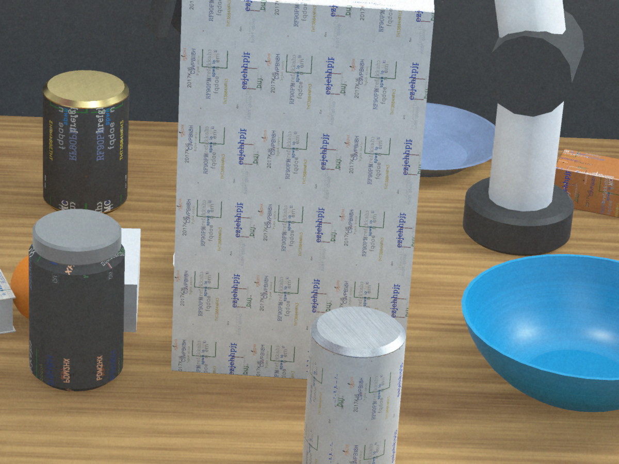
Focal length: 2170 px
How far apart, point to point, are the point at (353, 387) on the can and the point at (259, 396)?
They're about 0.17 m apart.

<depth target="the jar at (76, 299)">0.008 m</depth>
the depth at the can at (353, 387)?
It's roughly 1.48 m from the lens.

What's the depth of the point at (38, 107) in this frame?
It's 2.17 m away.

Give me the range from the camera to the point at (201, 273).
Roughly 1.62 m.

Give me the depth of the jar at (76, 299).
I think there's been a mix-up: it looks like 1.59 m, not 0.008 m.

